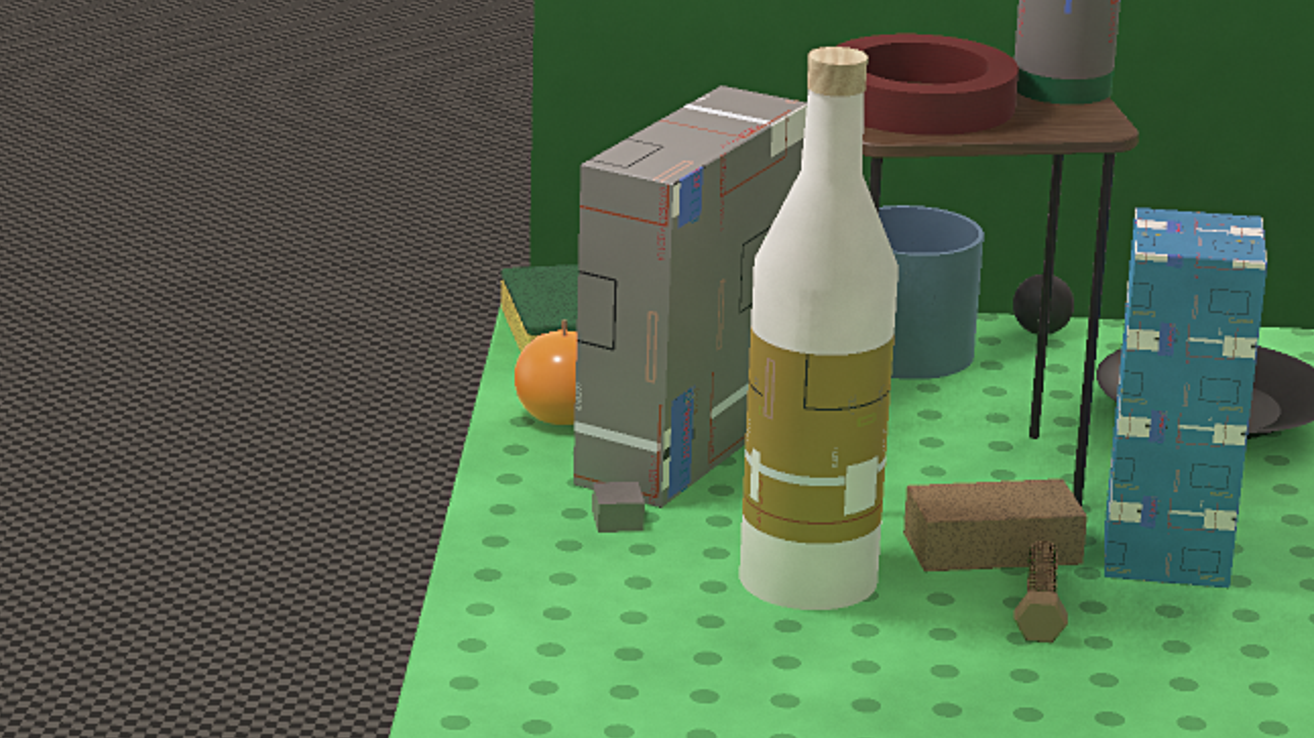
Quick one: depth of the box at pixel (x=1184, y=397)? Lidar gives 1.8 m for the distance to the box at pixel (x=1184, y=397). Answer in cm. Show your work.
Distance: about 180.0 cm (given)
Answer: 180.0 cm
